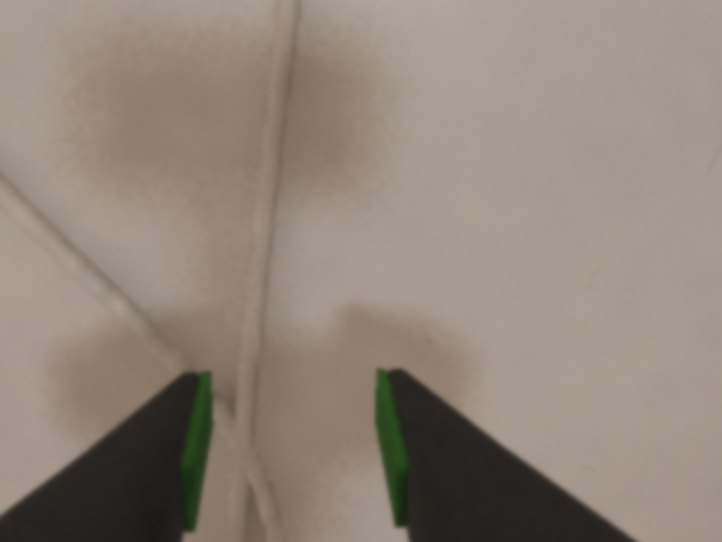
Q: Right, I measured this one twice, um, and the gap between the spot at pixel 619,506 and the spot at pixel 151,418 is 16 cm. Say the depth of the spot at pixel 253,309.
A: 19.1 cm
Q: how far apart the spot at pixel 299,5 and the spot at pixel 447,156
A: 5.1 cm
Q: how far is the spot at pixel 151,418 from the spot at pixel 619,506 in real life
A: 16 cm
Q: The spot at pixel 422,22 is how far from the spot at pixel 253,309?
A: 8.1 cm
